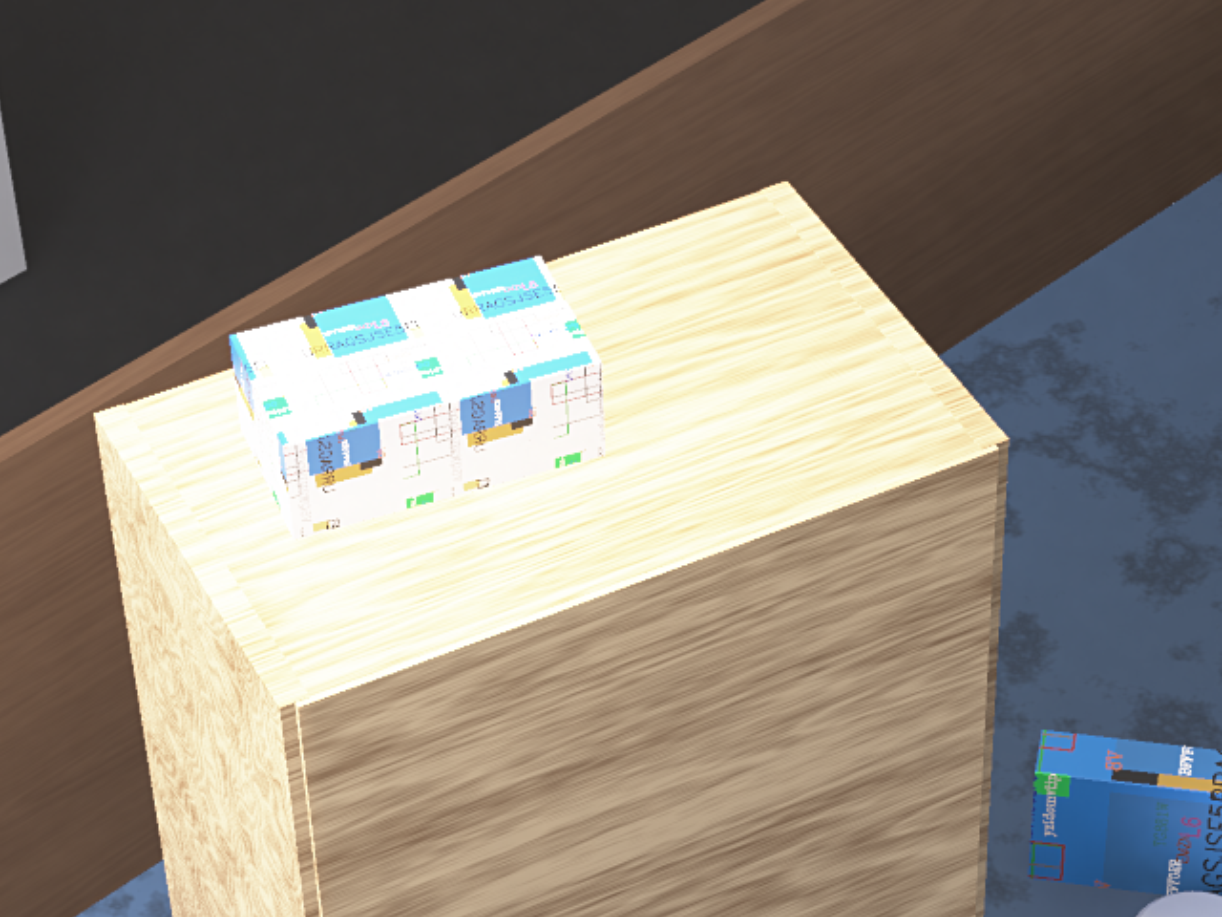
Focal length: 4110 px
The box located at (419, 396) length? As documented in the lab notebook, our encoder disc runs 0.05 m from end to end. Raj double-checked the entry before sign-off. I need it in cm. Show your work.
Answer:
Distance from the camera ≈ 207.2 cm
Edge pixels: (248, 441), (594, 351)
Size in the image = √((594 − 248)² + (441 − 351)²) = 358 px
Physical size = distance from the camera × size in the image ÷ focal length = 207.2 × 358 ÷ 4110 = 18.0 cm
